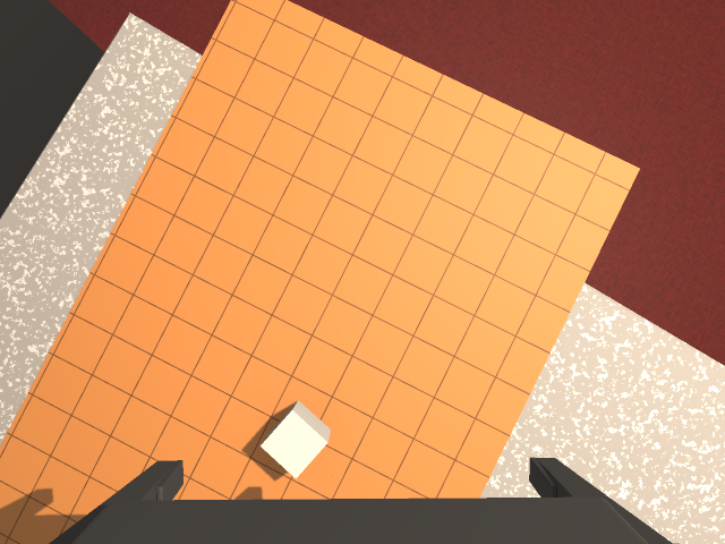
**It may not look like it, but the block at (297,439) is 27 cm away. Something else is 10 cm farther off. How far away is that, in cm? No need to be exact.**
37 cm

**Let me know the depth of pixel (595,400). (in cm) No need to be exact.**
30 cm

